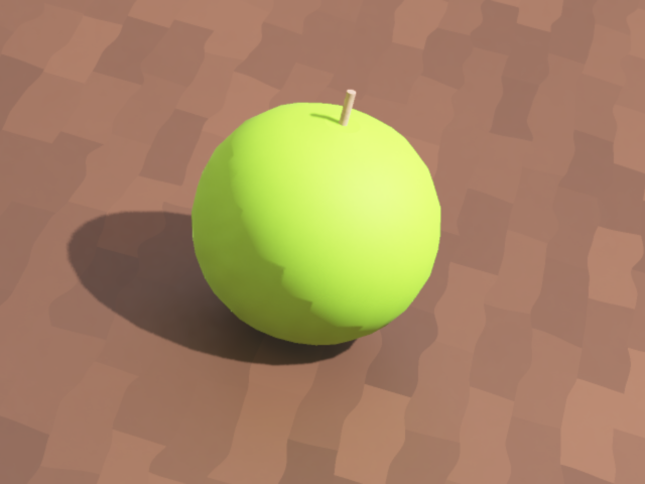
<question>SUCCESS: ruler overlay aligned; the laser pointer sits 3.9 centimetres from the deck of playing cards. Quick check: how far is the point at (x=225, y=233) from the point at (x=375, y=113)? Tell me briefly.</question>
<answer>As the crow flies, the point at (x=225, y=233) to the point at (x=375, y=113) is 18 centimetres.</answer>
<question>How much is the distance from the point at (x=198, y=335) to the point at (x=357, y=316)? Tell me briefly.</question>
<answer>The point at (x=198, y=335) and the point at (x=357, y=316) are 5 centimetres apart.</answer>
